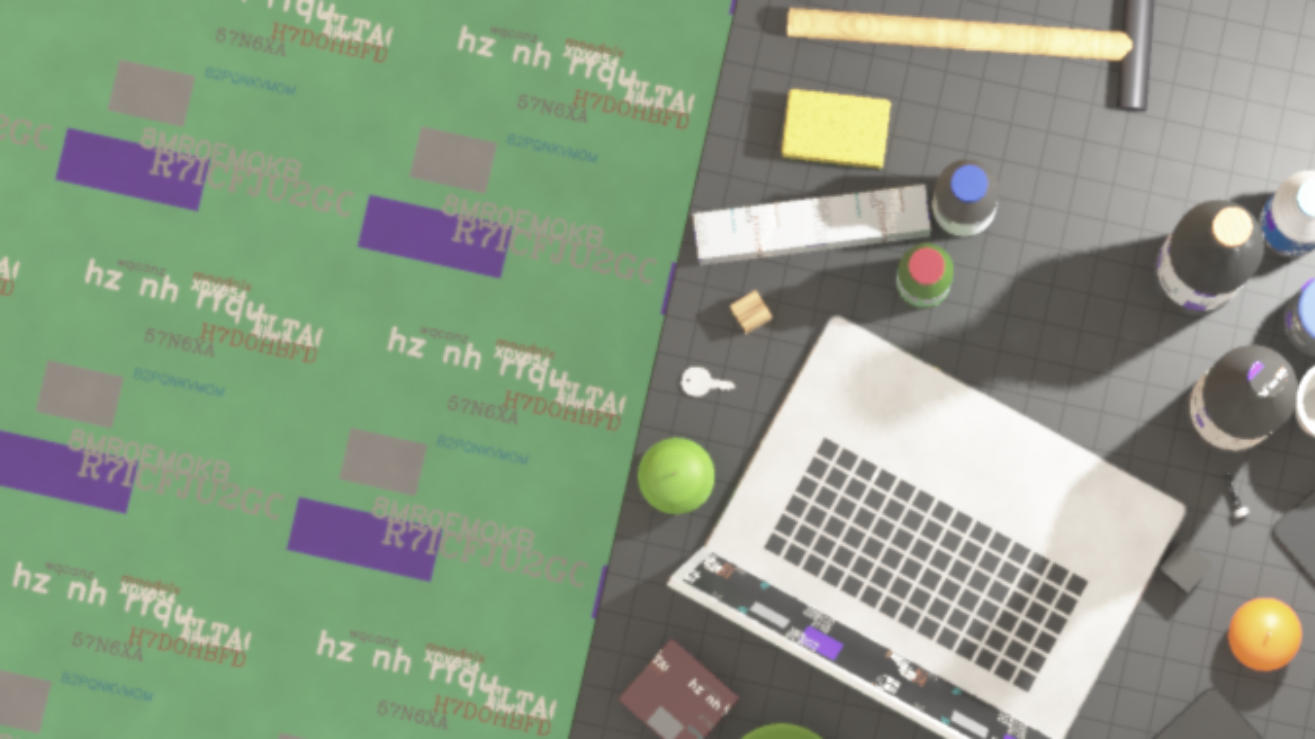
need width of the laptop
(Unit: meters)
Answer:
0.35 m
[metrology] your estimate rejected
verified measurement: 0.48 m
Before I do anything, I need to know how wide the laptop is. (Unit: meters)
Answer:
0.48 m
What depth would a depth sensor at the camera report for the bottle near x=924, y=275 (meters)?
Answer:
4.42 m
